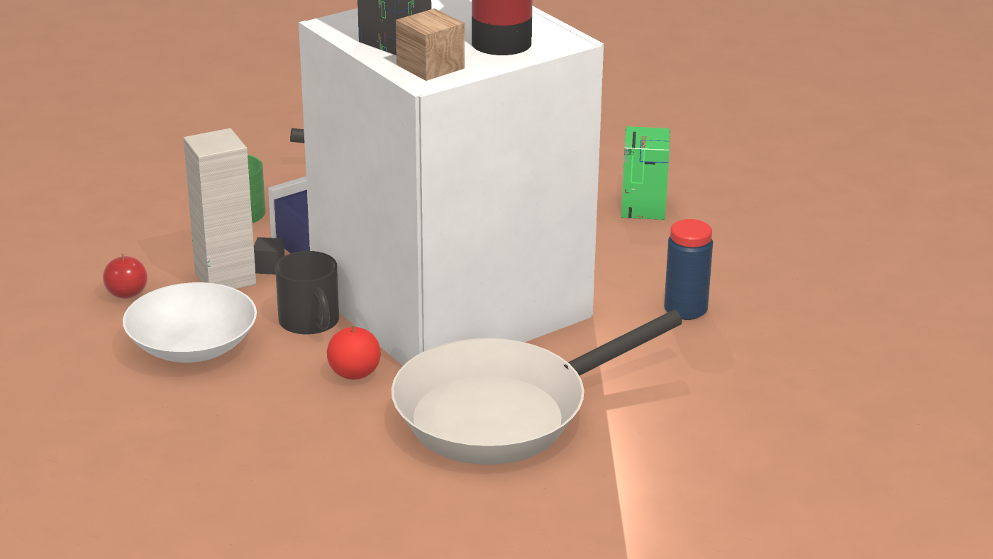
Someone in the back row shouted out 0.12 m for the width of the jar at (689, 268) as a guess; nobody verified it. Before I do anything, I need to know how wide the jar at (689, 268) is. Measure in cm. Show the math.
Distance from the camera ≈ 248.0 cm
Endpoints: (667, 268), (710, 270)
Apparent size = sqrt((710 - 667)^2 + (270 - 268)^2) = 43 px
Focal length ≈ 1840 px
True size = distance from the camera * apparent size / focal length = 248.0 * 43 / 1840 = 5.8 cm
